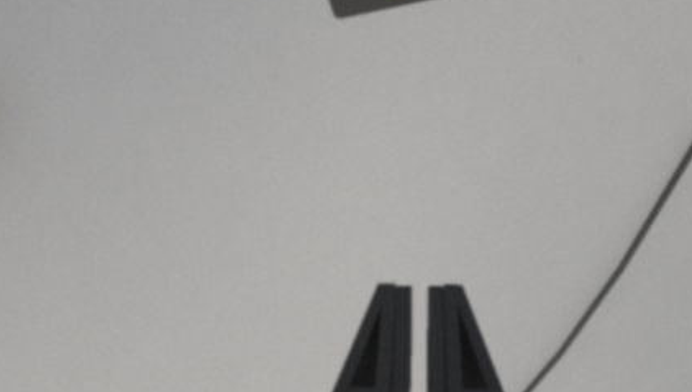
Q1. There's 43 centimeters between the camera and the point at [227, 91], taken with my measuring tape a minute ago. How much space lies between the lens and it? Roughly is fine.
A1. 43 centimeters.

